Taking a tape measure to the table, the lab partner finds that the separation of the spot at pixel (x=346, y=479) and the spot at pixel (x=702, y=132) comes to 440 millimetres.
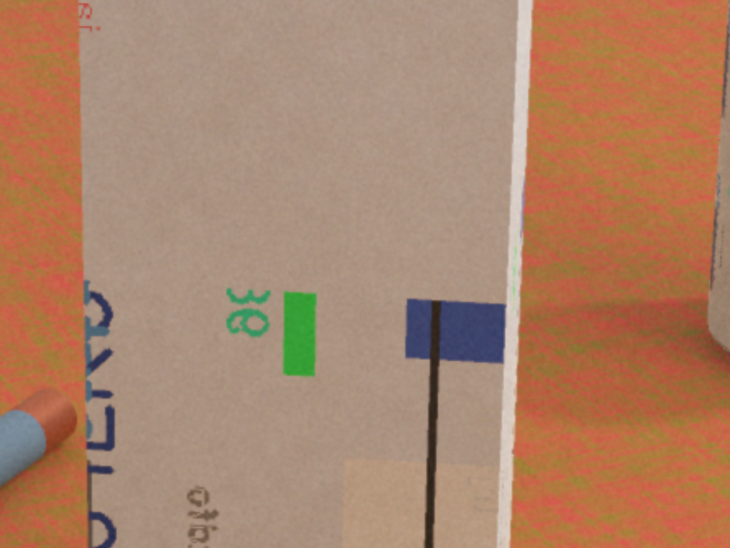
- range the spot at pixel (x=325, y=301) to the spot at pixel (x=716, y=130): 452 millimetres
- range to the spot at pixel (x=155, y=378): 587 millimetres
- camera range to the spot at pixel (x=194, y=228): 574 millimetres
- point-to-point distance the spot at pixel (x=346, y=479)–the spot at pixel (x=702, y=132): 440 millimetres
